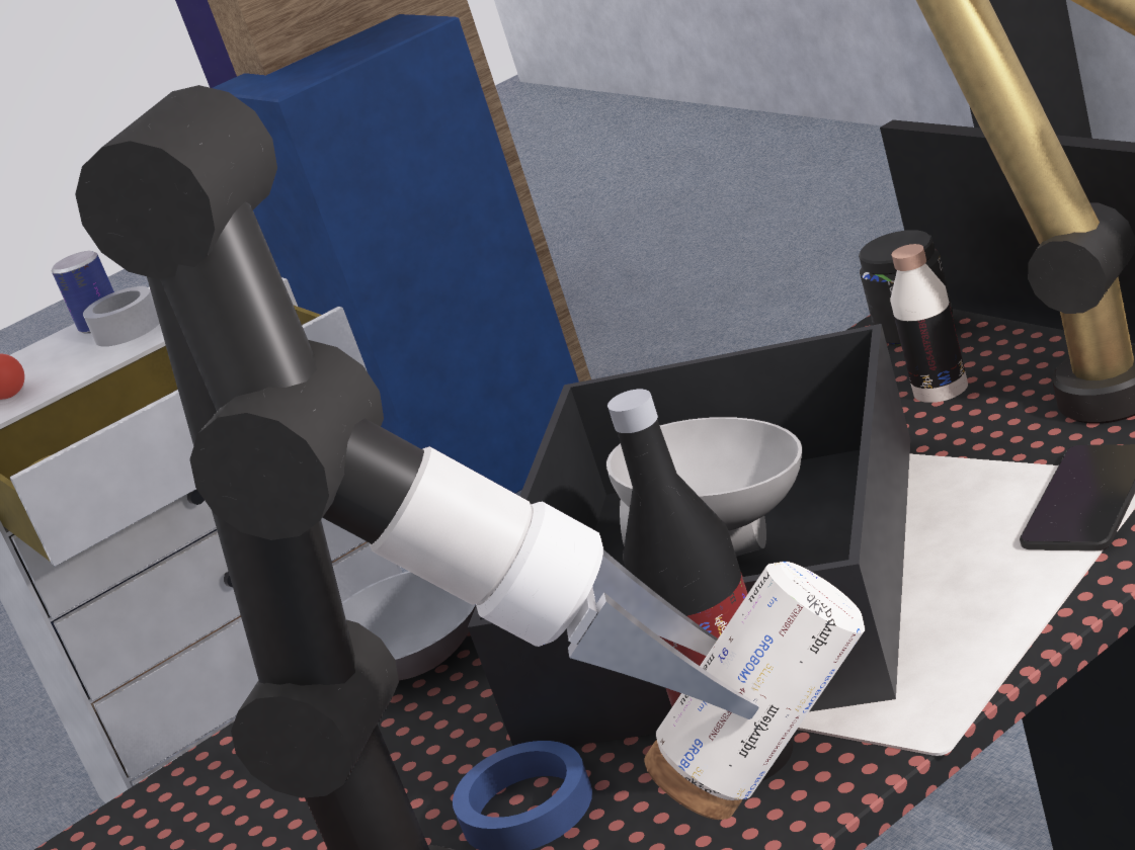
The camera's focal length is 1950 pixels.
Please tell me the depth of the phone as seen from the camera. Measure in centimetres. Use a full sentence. In camera coordinates, the phone has a depth of 160 cm.
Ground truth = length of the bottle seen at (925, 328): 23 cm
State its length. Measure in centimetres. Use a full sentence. The overall length of the bottle seen at (925, 328) works out to 23 cm.
